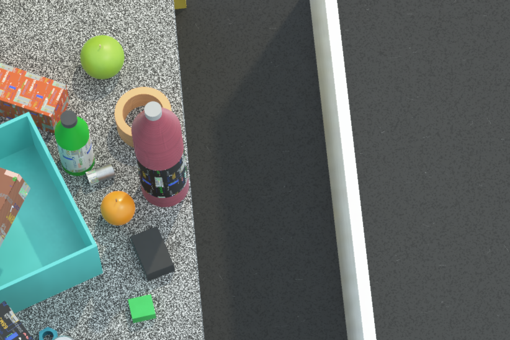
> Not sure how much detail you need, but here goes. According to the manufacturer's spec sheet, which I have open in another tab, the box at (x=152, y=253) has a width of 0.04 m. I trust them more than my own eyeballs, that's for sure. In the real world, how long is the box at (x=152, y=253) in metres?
0.07 m
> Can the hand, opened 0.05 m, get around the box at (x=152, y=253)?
Yes
